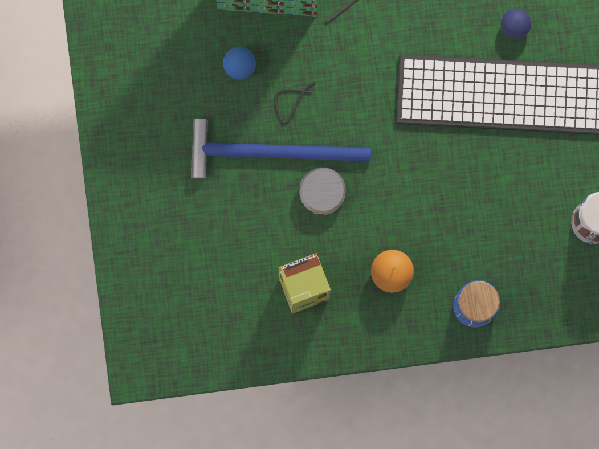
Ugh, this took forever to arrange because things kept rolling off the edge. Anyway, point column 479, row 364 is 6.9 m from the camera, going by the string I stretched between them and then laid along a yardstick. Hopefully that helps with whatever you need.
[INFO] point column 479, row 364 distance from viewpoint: 6.9 m.
